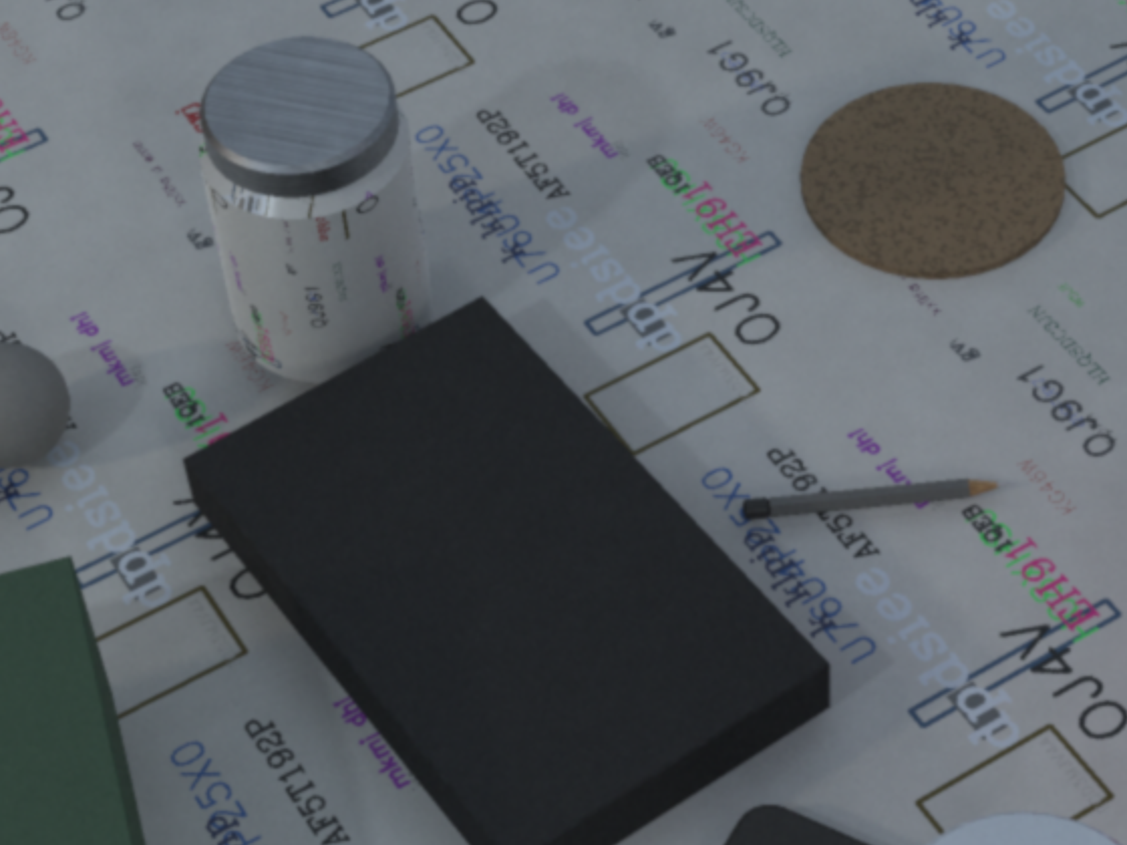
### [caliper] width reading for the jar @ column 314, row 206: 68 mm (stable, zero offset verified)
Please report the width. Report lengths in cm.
6.8 centimetres wide.

